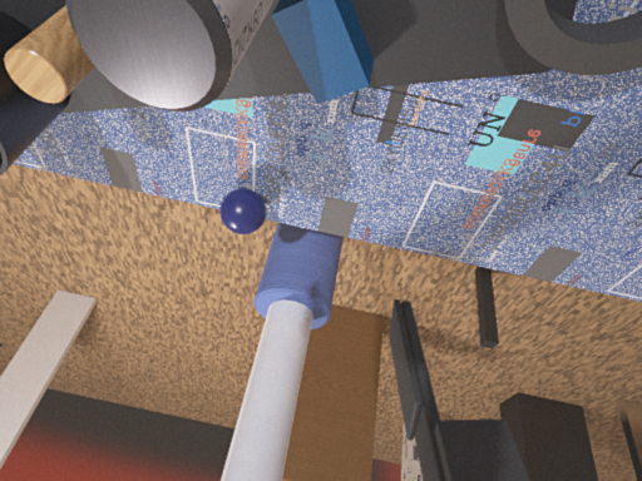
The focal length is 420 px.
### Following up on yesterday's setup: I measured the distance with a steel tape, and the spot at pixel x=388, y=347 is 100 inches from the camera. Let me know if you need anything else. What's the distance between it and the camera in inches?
100 inches

